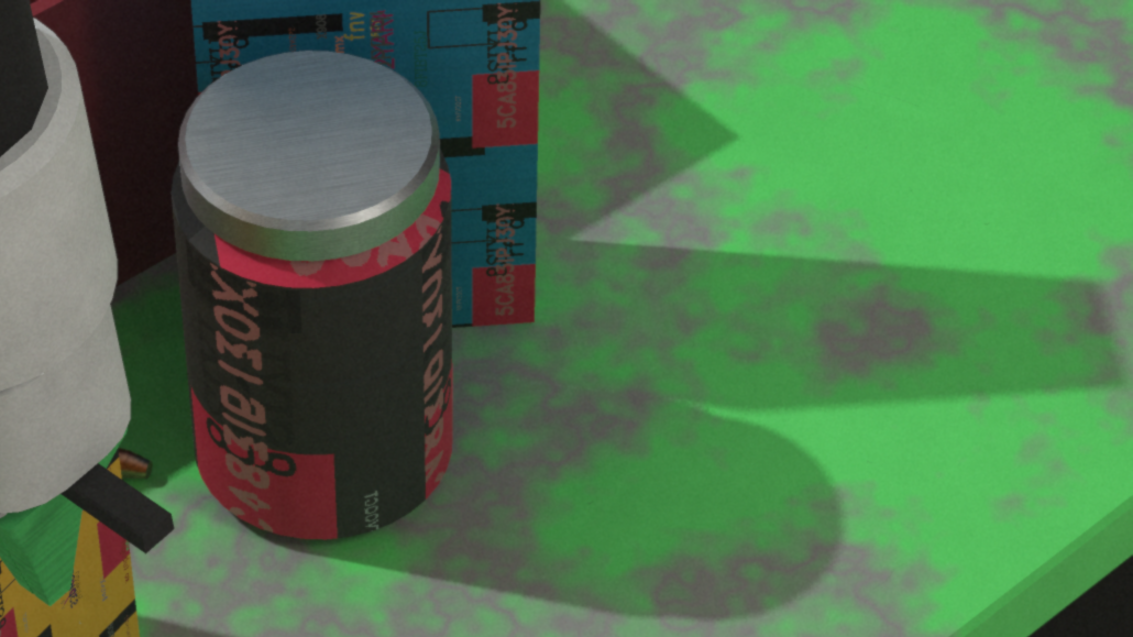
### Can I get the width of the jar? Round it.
The true width of the jar is 7 centimeters.

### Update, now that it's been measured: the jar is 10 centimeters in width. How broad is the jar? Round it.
In reality, the jar is 10 centimeters wide.

